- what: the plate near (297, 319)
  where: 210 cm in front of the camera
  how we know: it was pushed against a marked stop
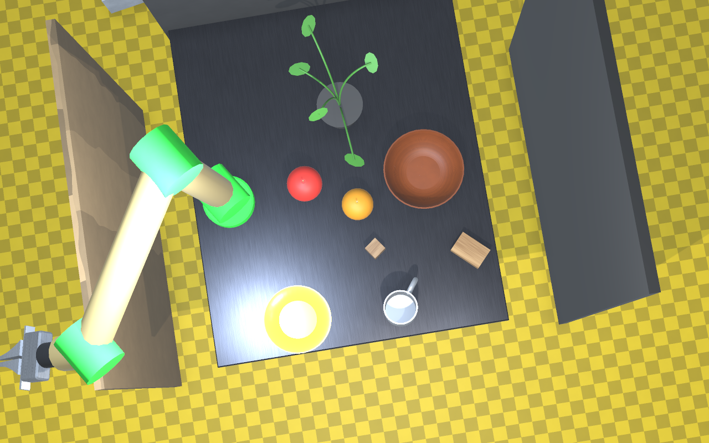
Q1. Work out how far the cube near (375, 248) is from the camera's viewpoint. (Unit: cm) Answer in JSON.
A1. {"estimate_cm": 209}

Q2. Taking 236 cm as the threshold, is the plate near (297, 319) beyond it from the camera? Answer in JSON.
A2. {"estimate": false}

